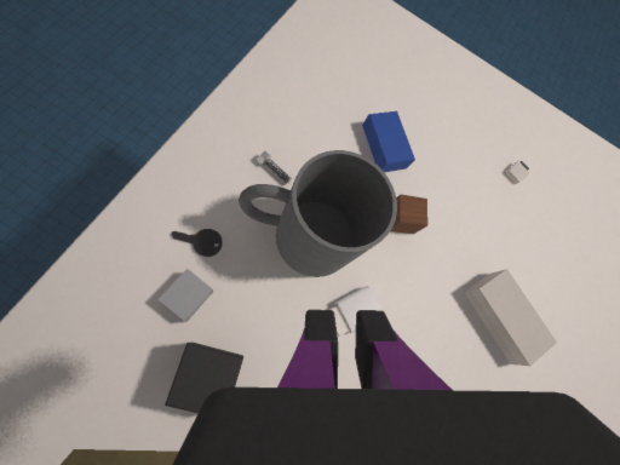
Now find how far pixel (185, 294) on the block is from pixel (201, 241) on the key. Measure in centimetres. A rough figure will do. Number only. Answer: 5
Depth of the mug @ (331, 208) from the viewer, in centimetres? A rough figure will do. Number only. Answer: 34
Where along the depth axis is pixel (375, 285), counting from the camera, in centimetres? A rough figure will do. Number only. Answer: 33
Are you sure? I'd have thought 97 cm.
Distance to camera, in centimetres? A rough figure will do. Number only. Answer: 33
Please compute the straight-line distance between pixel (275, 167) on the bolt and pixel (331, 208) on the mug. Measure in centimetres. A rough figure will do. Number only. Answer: 7
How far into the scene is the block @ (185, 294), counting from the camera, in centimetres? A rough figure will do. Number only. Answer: 28
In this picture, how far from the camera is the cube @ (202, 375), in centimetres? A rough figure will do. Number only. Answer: 24
